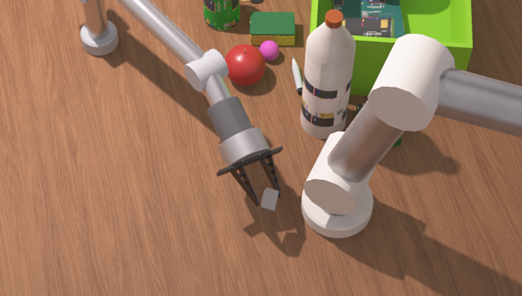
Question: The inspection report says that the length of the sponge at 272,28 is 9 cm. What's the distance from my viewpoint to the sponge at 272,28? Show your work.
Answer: True span = 9.0 cm (given)
Endpoints: (250, 28), (294, 28)
Span in pixels = 294 - 250 = 44 px
Focal length: about 1110 px
Distance = focal length * true span / span in pixels = 1110 * 9.0 / 44 = 227.0 cm
